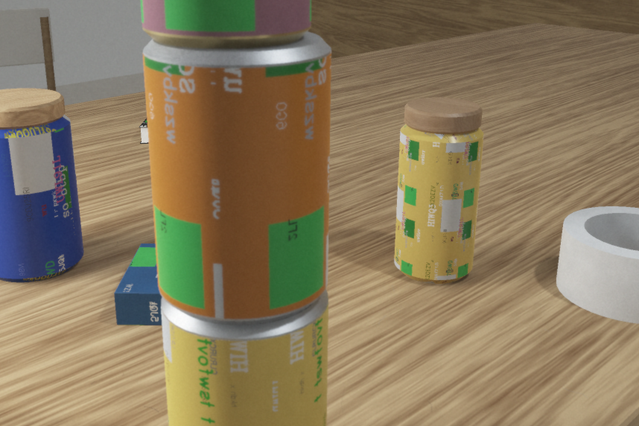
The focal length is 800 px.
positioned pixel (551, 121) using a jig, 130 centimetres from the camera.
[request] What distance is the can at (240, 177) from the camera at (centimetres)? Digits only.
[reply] 35.7
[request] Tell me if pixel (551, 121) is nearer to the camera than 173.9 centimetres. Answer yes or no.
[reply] yes
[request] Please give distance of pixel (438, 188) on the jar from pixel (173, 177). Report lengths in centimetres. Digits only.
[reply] 37.1
